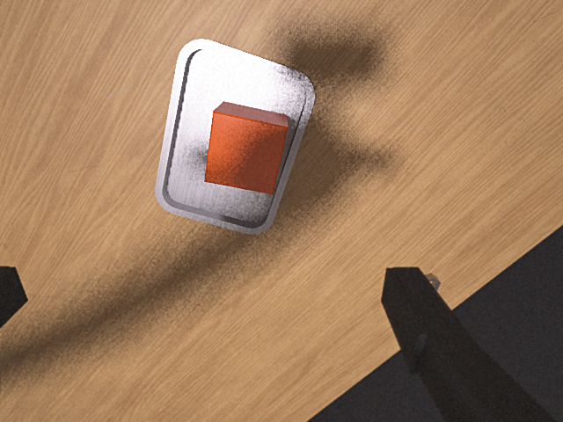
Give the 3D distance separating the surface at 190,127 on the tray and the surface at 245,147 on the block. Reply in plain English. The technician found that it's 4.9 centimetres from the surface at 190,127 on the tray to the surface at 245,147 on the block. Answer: In the real scene, the surface at 190,127 on the tray and the surface at 245,147 on the block are separated by 4.9 centimetres, point to point.
